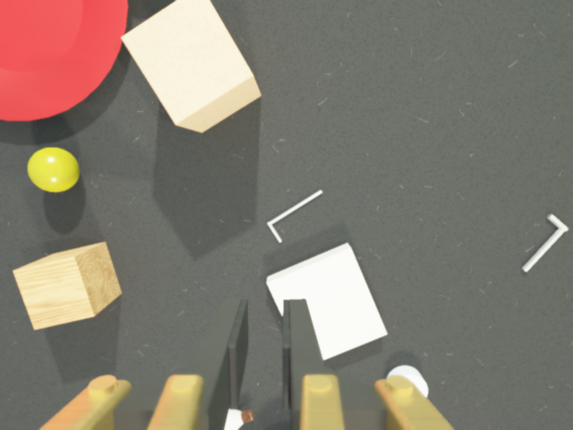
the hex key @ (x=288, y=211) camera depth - 0.384 m
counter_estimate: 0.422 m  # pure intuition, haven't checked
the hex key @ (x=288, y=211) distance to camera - 0.384 m
